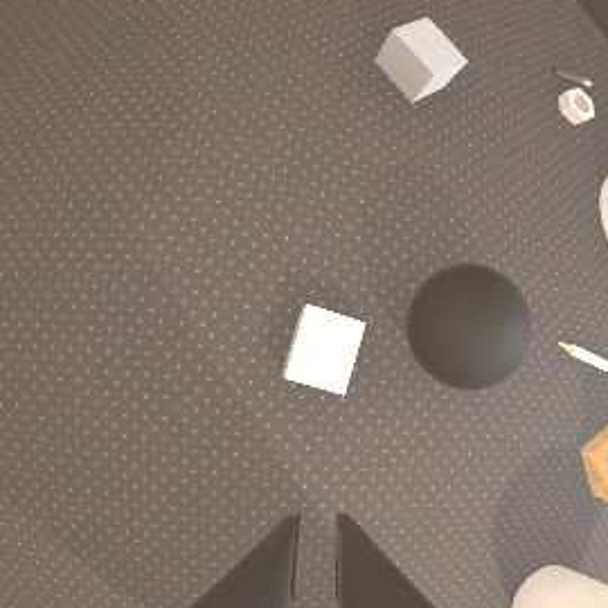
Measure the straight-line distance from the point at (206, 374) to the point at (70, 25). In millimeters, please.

259

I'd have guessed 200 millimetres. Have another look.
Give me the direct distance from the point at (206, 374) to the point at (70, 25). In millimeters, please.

259

